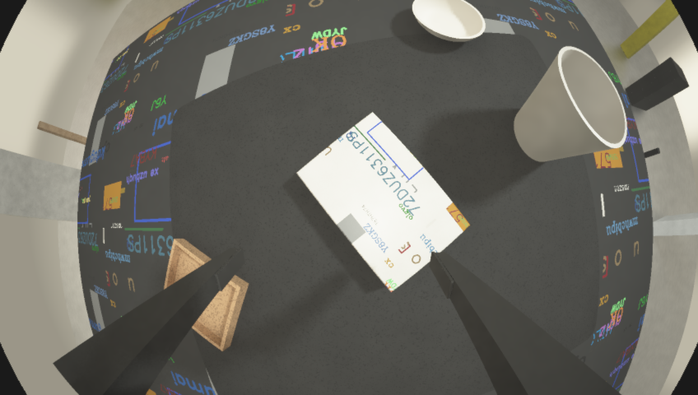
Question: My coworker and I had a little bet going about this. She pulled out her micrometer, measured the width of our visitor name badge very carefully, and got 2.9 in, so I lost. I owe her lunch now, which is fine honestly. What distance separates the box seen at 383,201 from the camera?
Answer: 6.7 in

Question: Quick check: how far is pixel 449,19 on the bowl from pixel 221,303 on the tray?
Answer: 15.5 in

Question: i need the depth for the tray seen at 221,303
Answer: 7.6 in

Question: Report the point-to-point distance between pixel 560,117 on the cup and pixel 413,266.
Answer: 6 in

